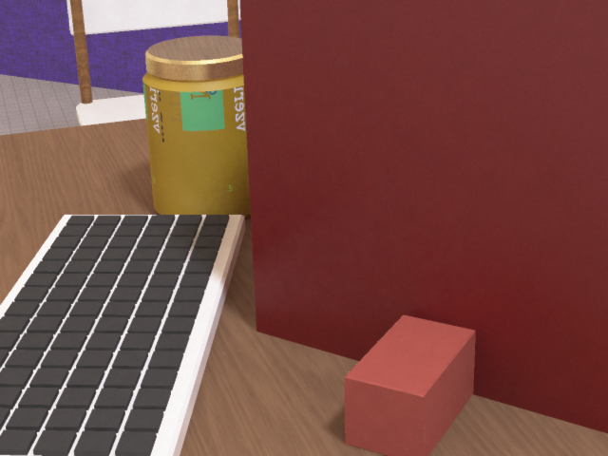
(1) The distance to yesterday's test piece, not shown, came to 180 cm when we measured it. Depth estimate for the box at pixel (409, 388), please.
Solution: 49.4 cm.
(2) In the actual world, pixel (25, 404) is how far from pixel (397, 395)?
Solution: 18.4 cm.
